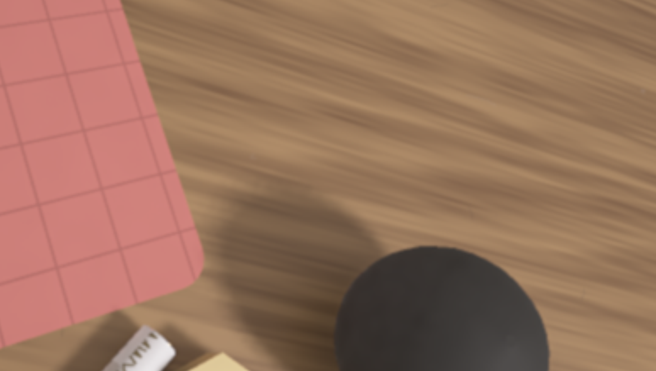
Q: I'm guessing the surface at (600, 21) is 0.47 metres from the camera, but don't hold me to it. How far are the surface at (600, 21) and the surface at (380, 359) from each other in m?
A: 0.256
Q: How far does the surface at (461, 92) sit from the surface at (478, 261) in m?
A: 0.118
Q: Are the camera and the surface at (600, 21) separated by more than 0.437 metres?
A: no
